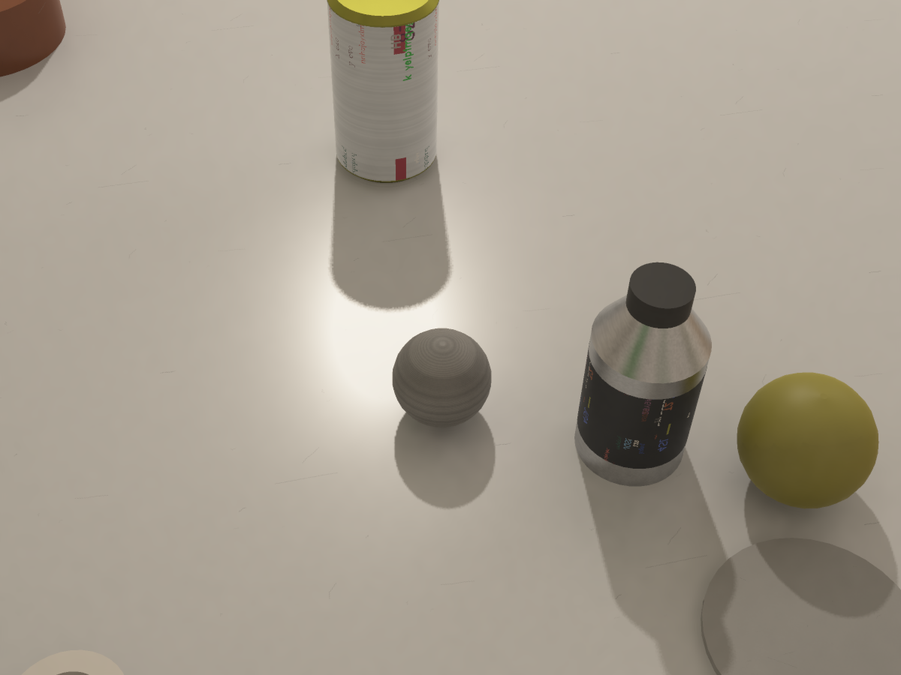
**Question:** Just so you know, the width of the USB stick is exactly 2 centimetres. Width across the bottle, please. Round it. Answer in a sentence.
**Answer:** The true width of the bottle is 6 centimetres.

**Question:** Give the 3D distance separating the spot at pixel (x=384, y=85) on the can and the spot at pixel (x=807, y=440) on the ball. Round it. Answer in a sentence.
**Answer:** The spot at pixel (x=384, y=85) on the can and the spot at pixel (x=807, y=440) on the ball are 32 centimetres apart.

